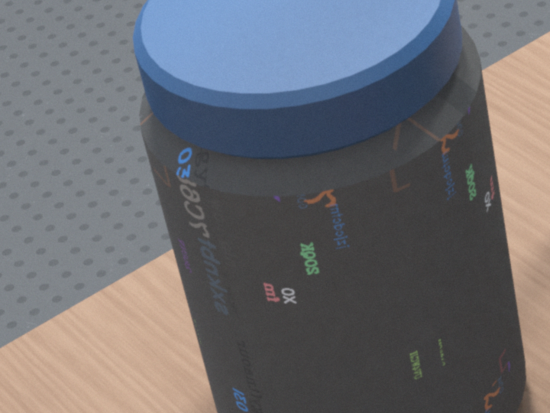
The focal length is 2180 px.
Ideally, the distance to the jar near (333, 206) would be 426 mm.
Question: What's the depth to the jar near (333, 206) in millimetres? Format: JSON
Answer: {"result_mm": 401}

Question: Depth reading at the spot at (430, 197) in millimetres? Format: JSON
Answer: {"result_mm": 409}

